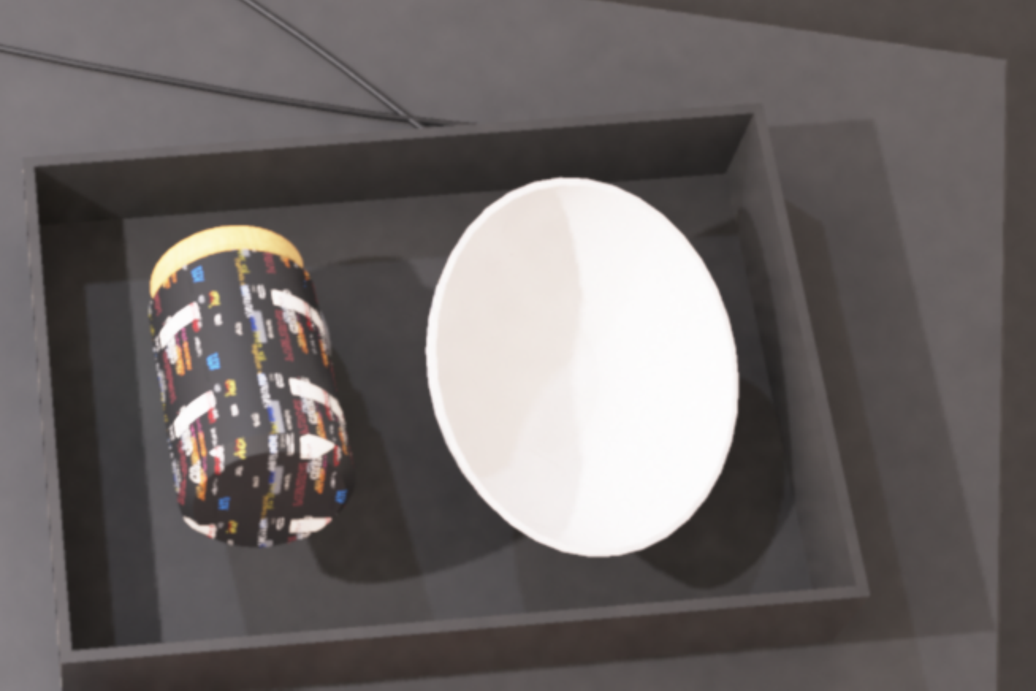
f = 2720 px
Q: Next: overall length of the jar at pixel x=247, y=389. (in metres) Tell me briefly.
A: Roughly 0.15 m.
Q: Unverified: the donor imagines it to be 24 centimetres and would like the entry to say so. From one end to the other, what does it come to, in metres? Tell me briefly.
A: I'd put the jar at pixel x=247, y=389 at 0.15 m.
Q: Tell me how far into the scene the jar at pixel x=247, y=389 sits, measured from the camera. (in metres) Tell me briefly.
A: About 1.24 m.
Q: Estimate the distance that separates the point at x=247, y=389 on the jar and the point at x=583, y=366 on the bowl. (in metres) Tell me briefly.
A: Looks like 0.2 m.
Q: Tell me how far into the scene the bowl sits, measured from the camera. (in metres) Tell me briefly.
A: Its depth is about 1.35 m.
